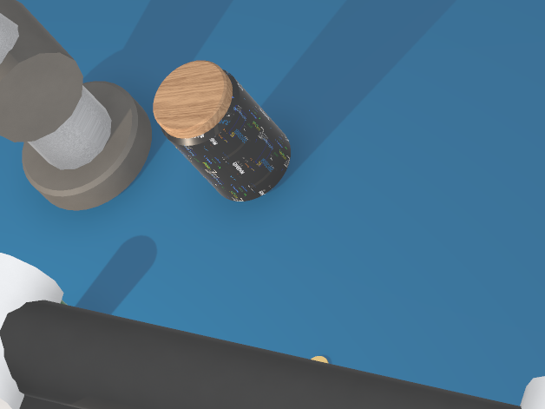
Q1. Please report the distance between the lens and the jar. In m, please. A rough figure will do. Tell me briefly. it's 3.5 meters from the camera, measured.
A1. The distance from the camera to the jar is 3.5 meters.

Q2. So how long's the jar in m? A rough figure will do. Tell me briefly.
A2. The span of the jar along its longest direction is 0.2 meters.

